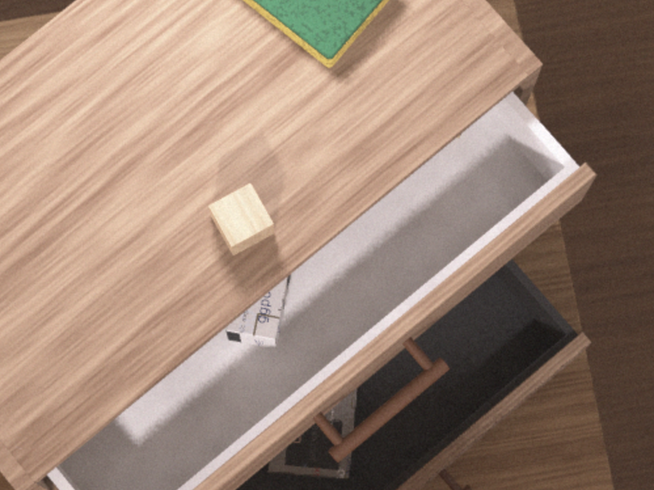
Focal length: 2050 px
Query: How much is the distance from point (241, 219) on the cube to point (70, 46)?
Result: About 0.6 feet.
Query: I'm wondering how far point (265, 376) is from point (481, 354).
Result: approx 1.5 feet
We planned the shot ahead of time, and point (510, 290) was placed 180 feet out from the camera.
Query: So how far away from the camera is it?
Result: It looks closer to 6.3 feet, so I'd double-check that 180 feet.
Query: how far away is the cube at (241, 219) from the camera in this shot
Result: Looks like 4.6 feet.
